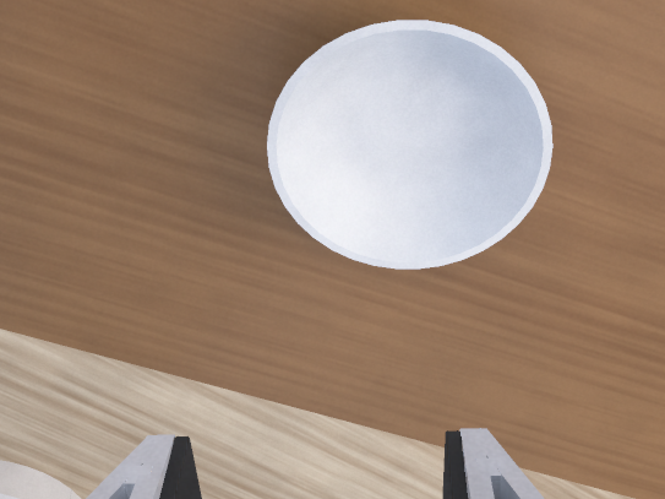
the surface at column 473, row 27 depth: 268 millimetres
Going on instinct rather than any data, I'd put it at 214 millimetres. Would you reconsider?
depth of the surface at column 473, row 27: 268 millimetres
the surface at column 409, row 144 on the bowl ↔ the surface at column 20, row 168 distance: 140 millimetres
